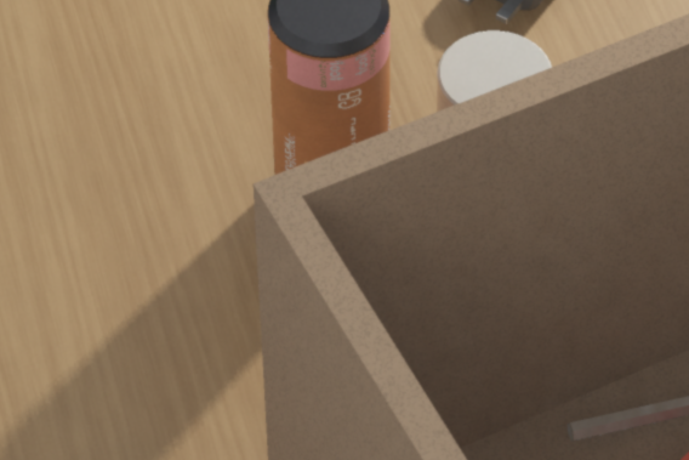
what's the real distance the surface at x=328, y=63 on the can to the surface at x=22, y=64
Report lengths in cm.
Approximately 22.4 centimeters

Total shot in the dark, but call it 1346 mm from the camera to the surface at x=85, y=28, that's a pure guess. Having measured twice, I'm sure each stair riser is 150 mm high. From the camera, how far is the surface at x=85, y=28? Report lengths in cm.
Approximately 142.8 centimeters

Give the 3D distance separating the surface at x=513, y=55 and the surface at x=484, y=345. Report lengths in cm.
Approximately 16.7 centimeters

